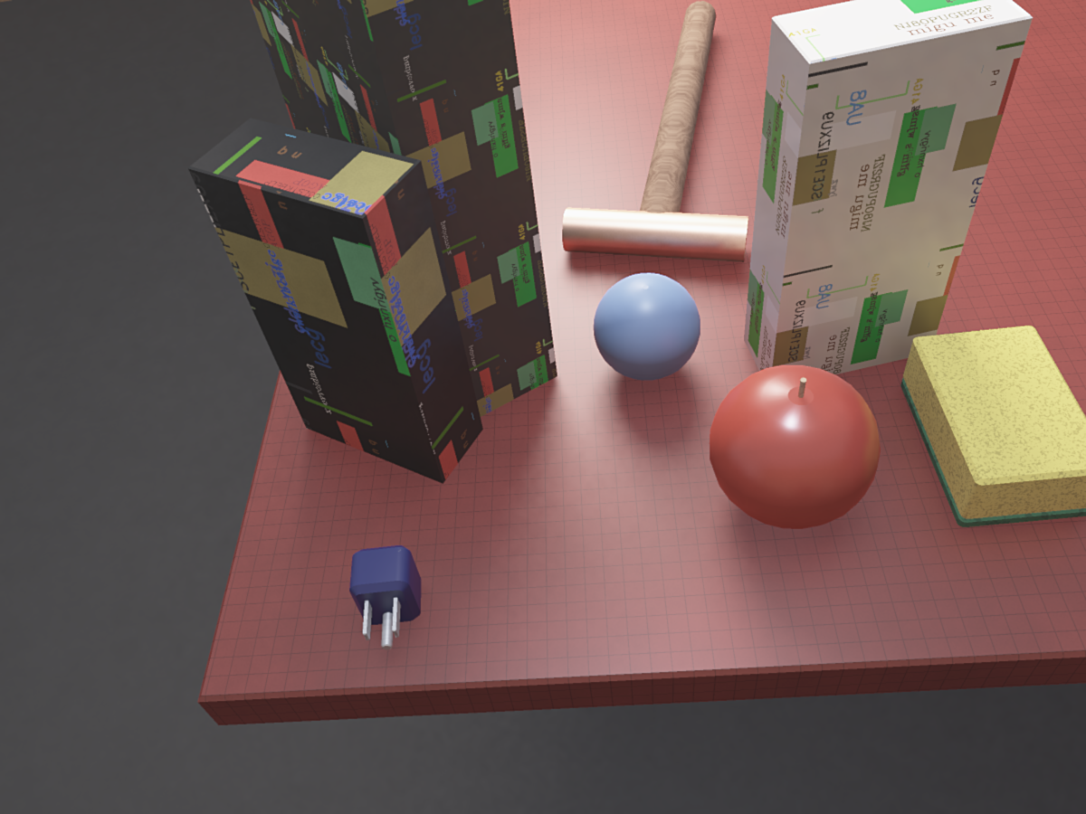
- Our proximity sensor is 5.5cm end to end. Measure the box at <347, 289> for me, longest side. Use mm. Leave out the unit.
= 183
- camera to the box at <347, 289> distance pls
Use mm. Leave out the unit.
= 388
